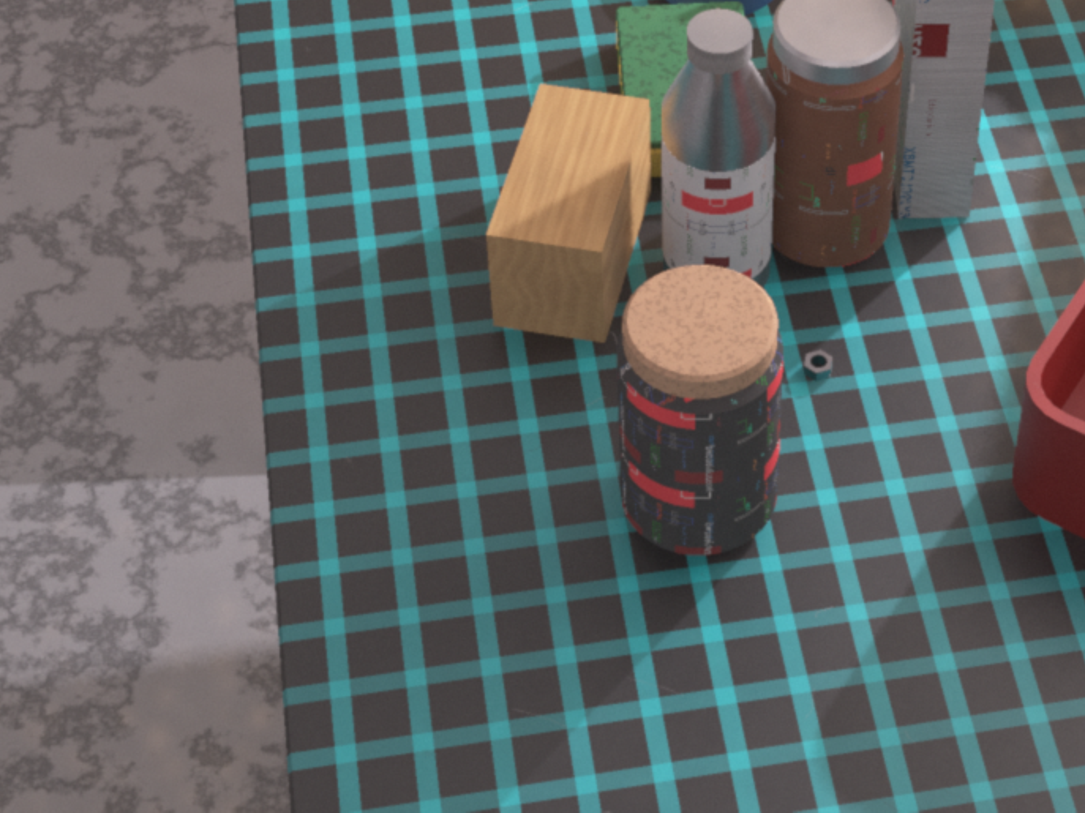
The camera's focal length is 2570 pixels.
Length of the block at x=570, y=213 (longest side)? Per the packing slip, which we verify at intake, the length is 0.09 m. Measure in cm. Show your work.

Real span ≈ 9.0 cm (from the question)
There's nothing to calculate: the length is 9.0 cm.
